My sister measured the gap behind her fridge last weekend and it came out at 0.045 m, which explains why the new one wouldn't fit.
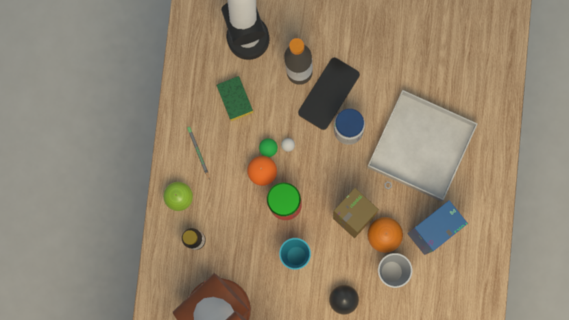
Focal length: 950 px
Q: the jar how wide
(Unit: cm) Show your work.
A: Distance: about 206.0 cm
Endpoints: (334, 126), (364, 126)
Size in pixels = 364 - 334 = 30 px
Actual size = distance * size in pixels / focal length = 206.0 * 30 / 950 = 6.5 cm
